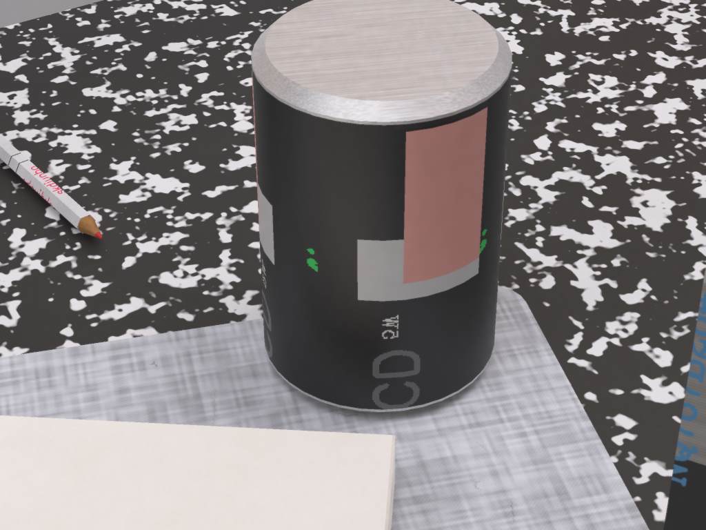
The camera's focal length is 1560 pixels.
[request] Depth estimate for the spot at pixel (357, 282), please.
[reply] approximately 445mm
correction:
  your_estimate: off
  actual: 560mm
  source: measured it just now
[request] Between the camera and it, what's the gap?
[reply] 560mm
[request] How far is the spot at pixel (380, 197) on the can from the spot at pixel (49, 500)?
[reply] approximately 153mm
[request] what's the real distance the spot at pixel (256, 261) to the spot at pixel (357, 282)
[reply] approximately 136mm
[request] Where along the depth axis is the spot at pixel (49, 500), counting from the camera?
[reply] approximately 529mm
